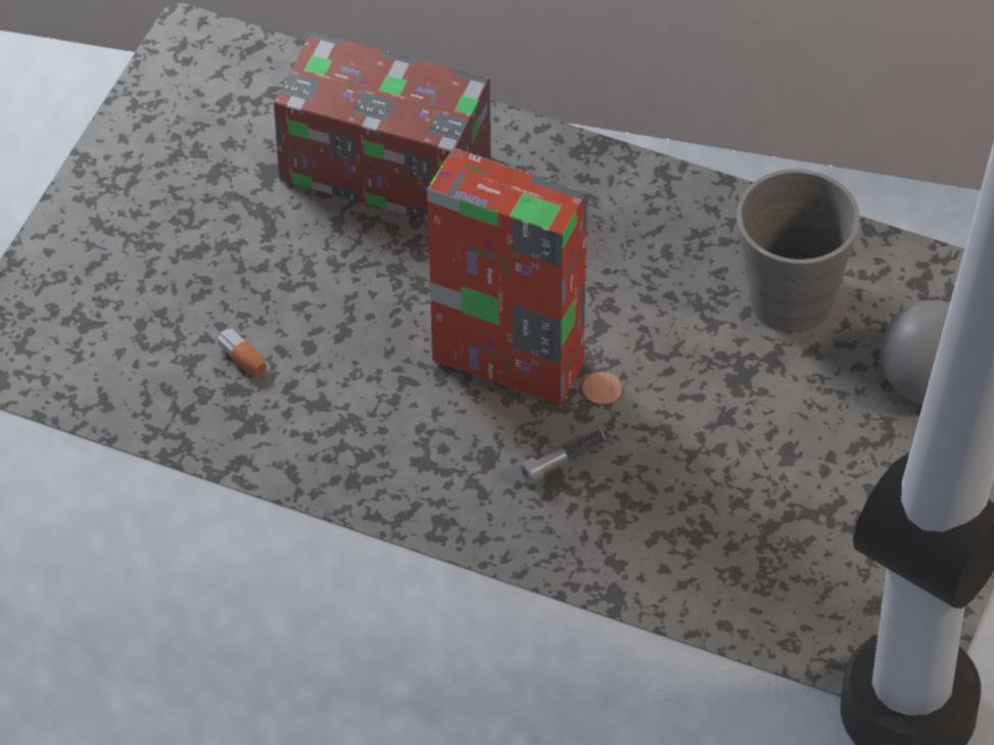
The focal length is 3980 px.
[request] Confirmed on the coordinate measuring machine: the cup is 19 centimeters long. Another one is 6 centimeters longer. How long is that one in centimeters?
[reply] 25
